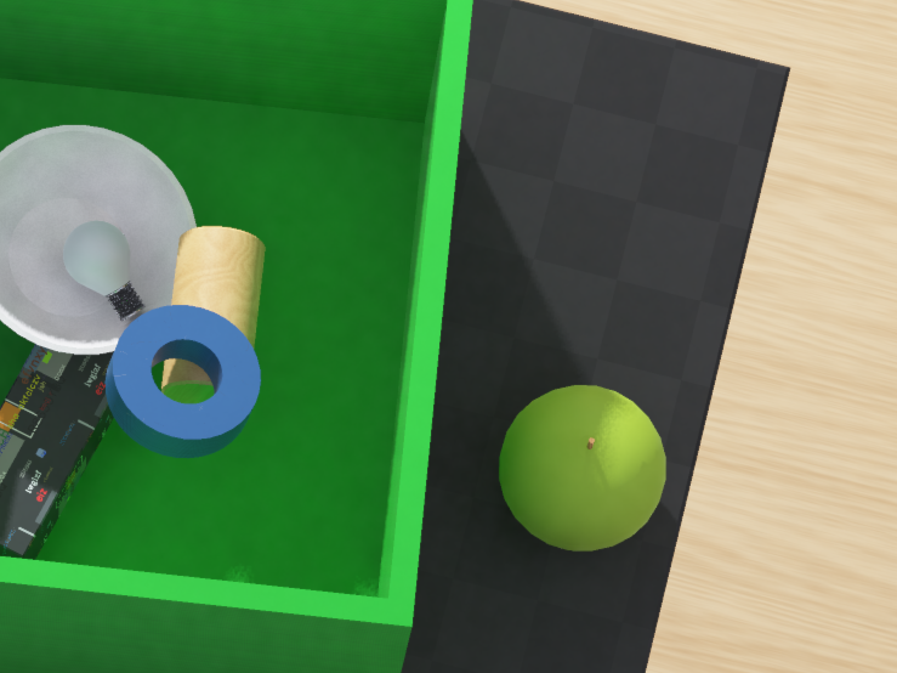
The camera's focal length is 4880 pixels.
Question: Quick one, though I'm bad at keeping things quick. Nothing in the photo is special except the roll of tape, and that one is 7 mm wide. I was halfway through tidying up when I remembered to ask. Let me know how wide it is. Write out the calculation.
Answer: 7 mm can't be right, so I'll go by the picture.
Depth ≈ 214.3 cm
Edge pixels: (113, 353), (251, 409)
Apparent size = √((251 − 113)² + (409 − 353)²) = 149 px
Real size = depth × apparent size ÷ focal length = 214.3 × 149 ÷ 4880 = 6.5 cm
